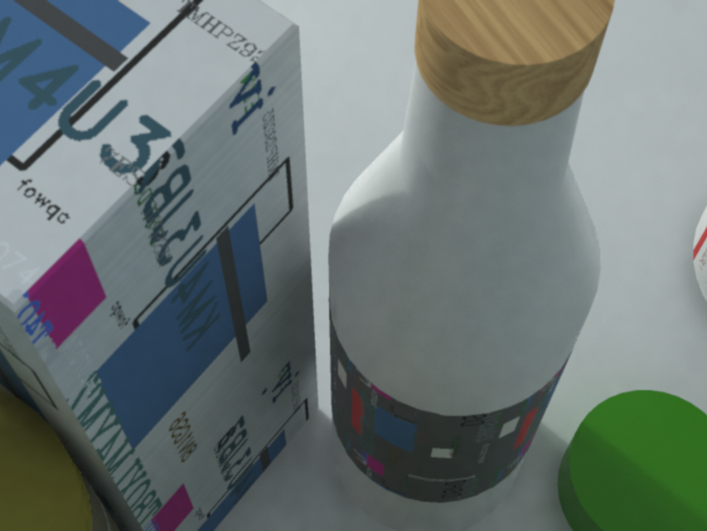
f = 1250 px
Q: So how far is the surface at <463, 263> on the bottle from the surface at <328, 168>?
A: About 20.9 centimeters
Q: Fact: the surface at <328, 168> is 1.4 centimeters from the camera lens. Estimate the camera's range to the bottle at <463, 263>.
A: About 23.9 centimeters
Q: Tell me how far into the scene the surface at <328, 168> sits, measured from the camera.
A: That 1.4 centimeters doesn't fit this picture. I'd estimate 44.4 centimeters.
